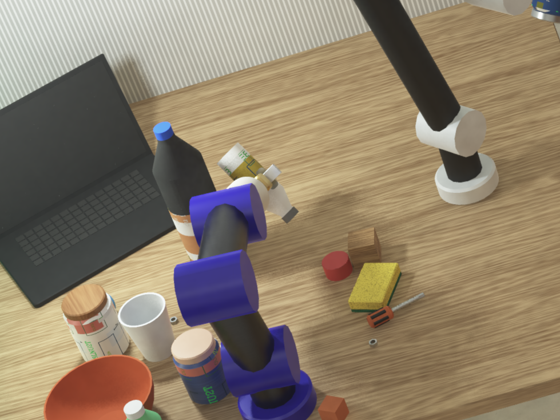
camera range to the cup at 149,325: 3.3m
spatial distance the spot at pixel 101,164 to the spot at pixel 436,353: 0.9m
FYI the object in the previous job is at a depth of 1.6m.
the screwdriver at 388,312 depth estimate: 3.3m
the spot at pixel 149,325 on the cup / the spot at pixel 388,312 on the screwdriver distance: 0.4m
